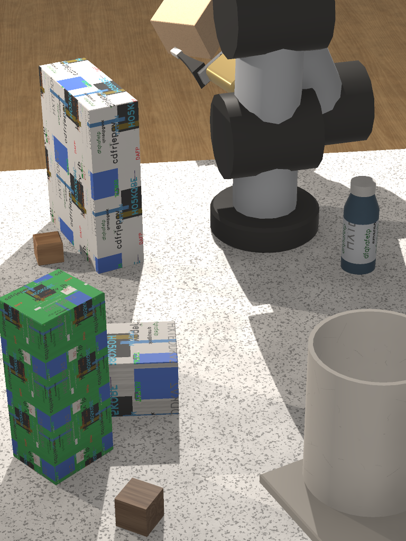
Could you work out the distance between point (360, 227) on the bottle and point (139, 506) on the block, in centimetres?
That's roughly 51.4 cm.
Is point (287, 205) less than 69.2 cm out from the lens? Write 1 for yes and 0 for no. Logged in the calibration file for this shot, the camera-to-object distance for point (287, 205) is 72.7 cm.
0
